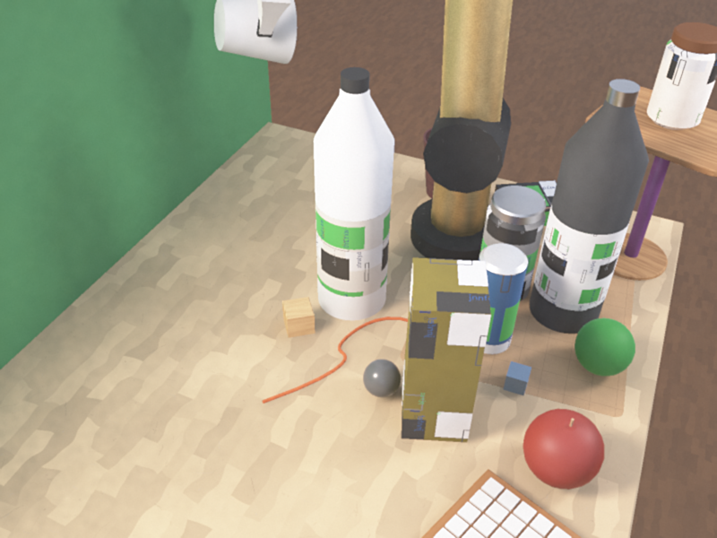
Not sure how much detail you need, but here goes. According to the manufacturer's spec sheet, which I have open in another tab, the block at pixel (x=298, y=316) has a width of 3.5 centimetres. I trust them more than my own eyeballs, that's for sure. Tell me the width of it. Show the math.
True span = 3.5 cm, as given
Answer: 3.5 cm
